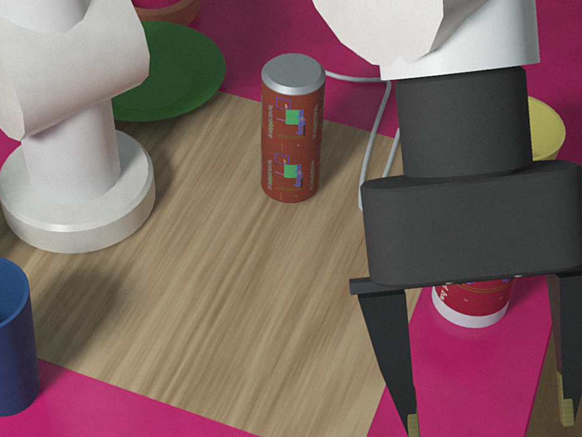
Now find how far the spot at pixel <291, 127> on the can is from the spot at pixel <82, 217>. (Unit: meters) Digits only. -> 0.19
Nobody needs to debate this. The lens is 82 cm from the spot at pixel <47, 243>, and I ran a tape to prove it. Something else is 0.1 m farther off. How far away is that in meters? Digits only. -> 0.92
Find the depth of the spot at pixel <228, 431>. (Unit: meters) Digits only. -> 0.719
